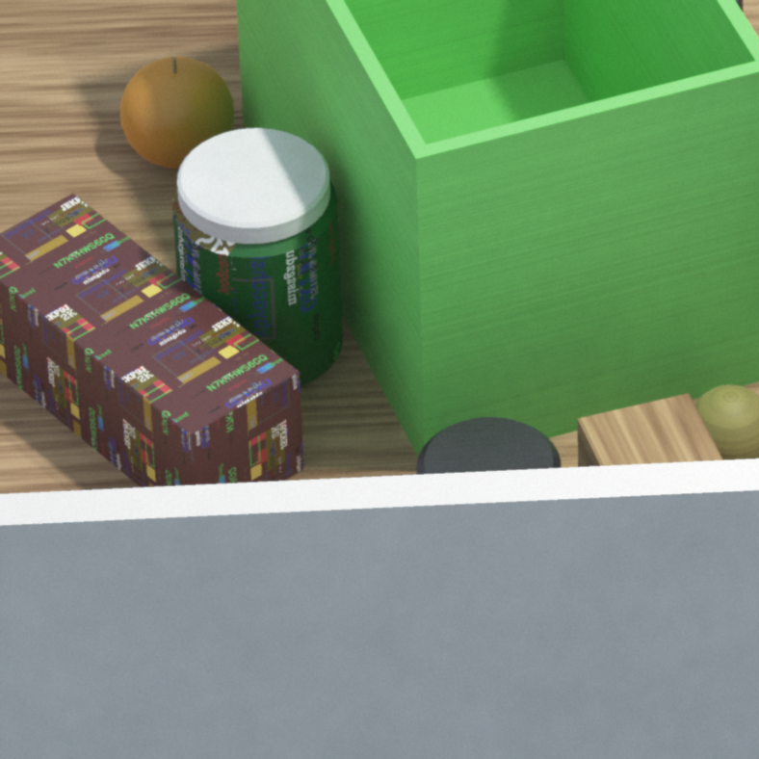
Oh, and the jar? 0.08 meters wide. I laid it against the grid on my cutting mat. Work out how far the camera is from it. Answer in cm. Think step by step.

Real size = 8.0 cm (as stated)
Opposite edges: (176, 261), (339, 254)
Size in pixels = √((339 - 176)² + (261 - 254)²) = 163 px
Focal length ≈ 6350 px
Depth = focal length × real size / size in pixels = 6350 × 8.0 / 163 = 311.7 cm
